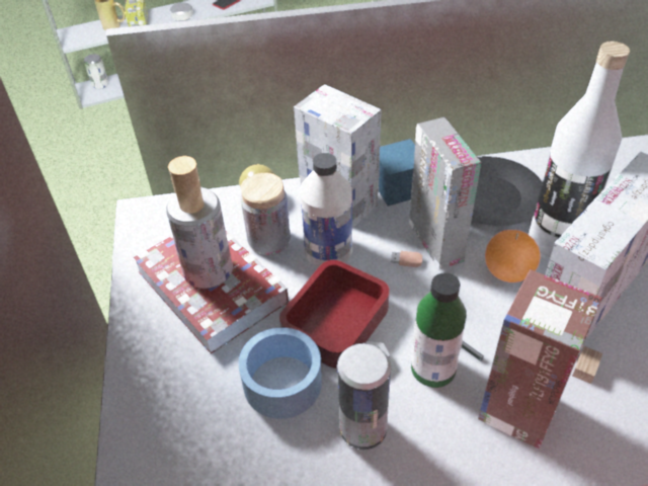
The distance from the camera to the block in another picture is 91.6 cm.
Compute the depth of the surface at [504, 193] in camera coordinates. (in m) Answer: about 1.034 meters
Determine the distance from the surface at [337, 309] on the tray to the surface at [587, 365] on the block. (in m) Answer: about 0.309 meters
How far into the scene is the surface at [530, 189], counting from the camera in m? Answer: about 1.028 meters
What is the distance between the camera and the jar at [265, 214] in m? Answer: about 0.904 meters
